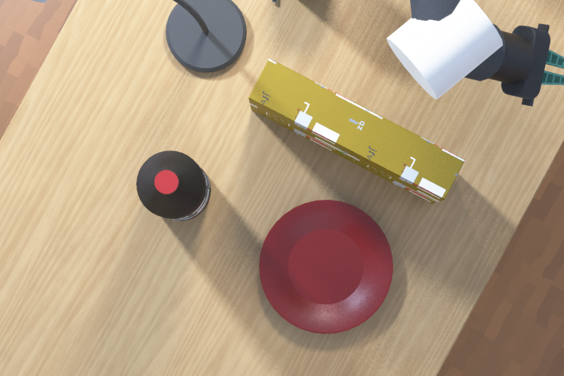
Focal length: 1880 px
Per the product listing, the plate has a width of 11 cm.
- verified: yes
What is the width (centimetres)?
11 cm
